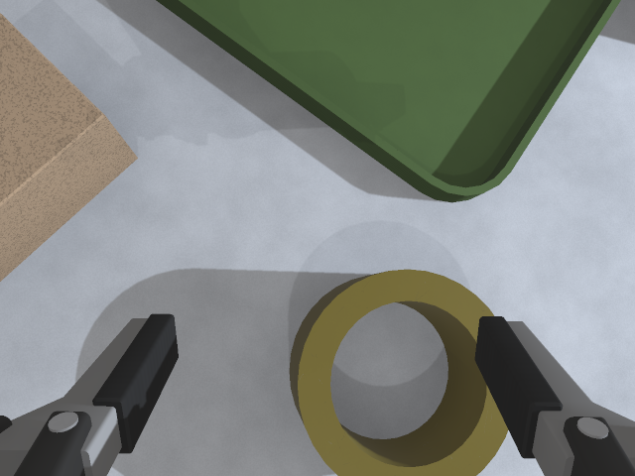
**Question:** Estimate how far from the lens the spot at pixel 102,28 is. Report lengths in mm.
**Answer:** 288

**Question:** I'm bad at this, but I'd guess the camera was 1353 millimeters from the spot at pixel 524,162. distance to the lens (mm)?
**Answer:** 313

